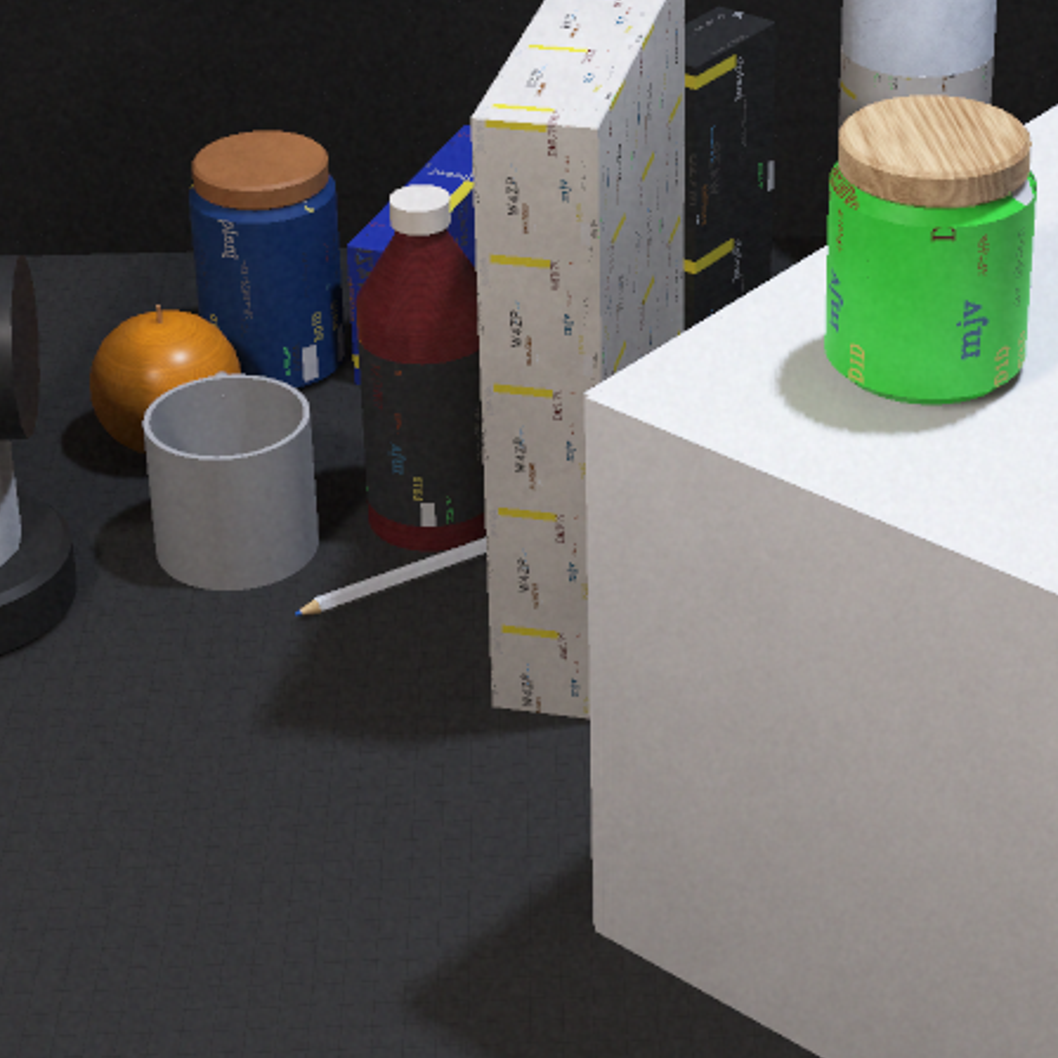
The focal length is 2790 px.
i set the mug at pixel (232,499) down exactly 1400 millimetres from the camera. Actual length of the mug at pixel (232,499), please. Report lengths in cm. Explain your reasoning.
Distance = 140.0 cm, as given
Endpoints: (223, 373), (238, 588)
Size in pixels = √((238 − 223)² + (588 − 373)²) = 216 px
Real size = distance × size in pixels ÷ focal length = 140.0 × 216 ÷ 2790 = 10.8 cm
